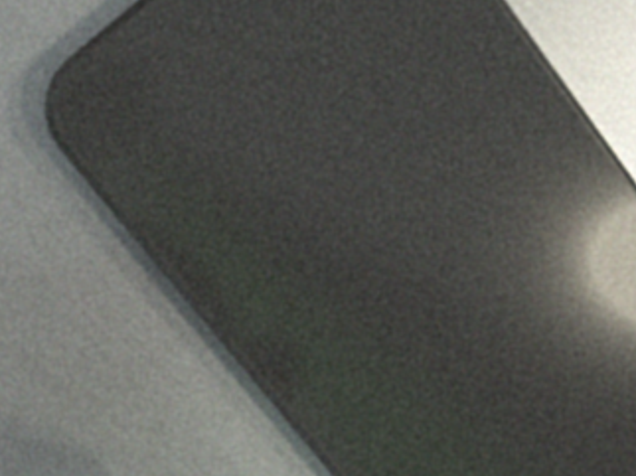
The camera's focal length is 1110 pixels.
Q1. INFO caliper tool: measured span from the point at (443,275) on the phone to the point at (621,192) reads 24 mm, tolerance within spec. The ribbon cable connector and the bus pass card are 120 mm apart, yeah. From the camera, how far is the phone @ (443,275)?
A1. Around 137 mm

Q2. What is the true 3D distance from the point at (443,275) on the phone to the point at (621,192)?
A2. 24 mm

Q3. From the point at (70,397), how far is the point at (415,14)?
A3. Around 62 mm

